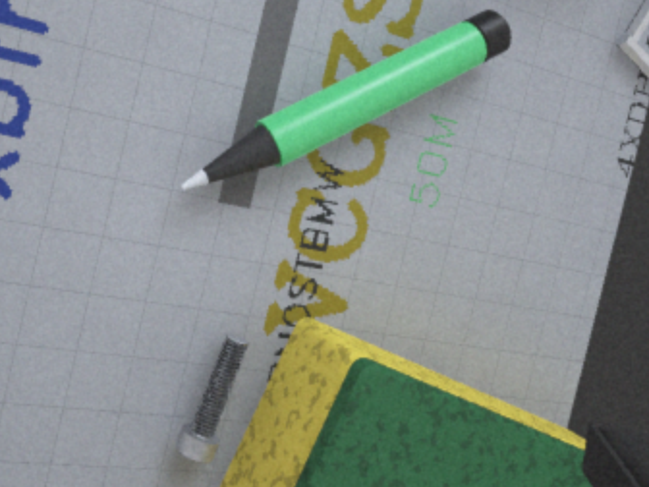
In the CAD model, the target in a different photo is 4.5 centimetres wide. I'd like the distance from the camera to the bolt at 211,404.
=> About 16.5 centimetres.
